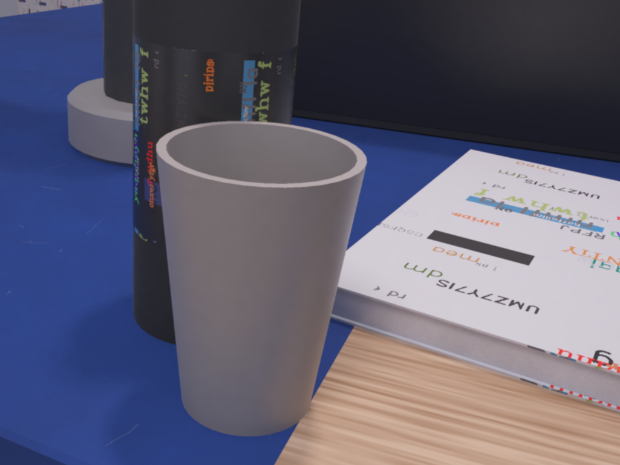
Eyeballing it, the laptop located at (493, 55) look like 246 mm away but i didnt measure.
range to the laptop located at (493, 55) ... 566 mm.
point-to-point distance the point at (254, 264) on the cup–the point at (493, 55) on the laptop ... 389 mm.
